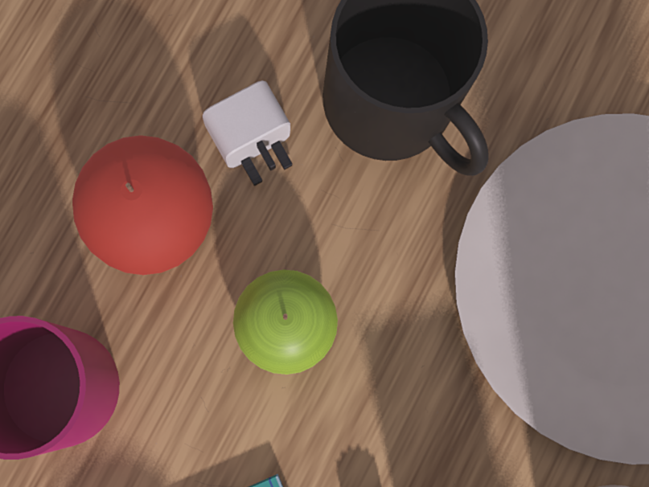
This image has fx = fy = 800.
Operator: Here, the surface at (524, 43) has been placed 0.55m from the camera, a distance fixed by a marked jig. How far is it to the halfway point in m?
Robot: 0.275m
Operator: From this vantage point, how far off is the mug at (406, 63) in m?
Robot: 0.539m
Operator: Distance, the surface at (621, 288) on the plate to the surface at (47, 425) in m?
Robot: 0.372m
